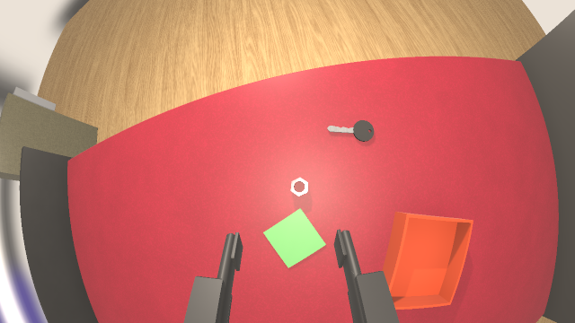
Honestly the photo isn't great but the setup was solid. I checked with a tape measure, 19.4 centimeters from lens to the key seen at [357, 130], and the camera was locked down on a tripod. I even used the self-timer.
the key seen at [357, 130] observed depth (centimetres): 19.4
